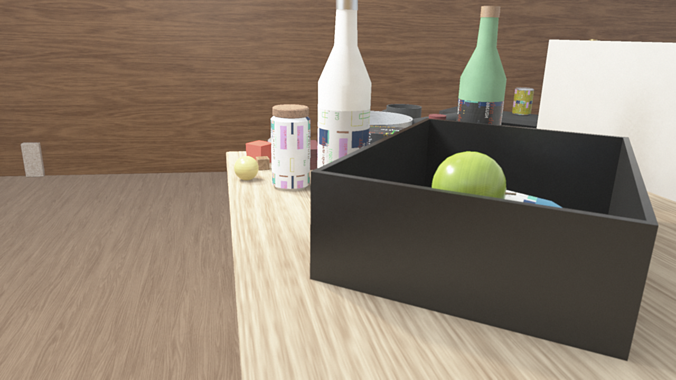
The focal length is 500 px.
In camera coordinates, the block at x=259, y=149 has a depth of 0.98 m.
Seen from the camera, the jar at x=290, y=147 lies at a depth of 0.81 m.
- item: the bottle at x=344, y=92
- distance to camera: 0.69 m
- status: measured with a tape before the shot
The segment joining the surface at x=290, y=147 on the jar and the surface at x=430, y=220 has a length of 0.4 m.
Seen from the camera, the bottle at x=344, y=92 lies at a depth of 0.69 m.
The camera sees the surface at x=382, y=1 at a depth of 3.59 m.
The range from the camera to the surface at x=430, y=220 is 0.46 m.
